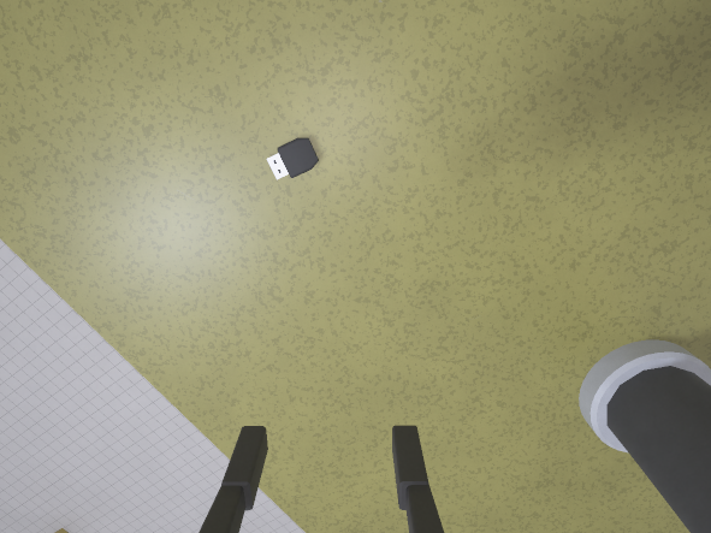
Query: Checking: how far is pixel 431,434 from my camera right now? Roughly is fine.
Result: approximately 35 centimetres
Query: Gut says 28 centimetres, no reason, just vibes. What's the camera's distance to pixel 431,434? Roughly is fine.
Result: approximately 35 centimetres
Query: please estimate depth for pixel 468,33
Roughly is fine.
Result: approximately 25 centimetres
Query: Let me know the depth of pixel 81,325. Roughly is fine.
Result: approximately 124 centimetres
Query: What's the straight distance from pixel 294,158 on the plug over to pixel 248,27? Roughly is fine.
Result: approximately 8 centimetres
